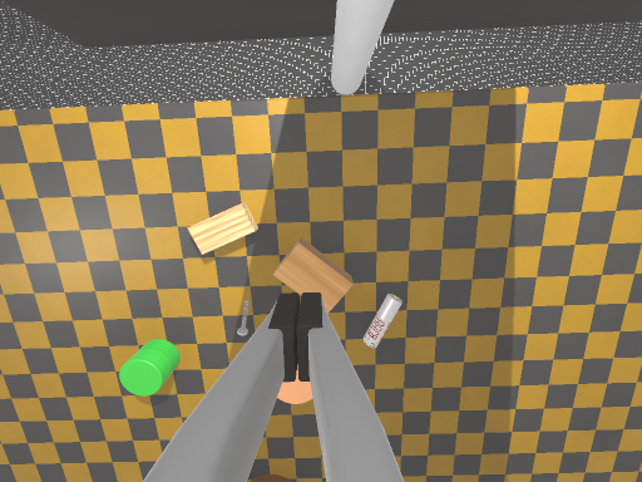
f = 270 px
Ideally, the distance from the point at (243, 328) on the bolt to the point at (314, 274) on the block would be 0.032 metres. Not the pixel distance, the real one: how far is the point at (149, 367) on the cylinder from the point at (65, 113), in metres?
0.215 metres
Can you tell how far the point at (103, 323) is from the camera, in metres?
0.252 metres
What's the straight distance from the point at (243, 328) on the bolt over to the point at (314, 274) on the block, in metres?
0.089 metres
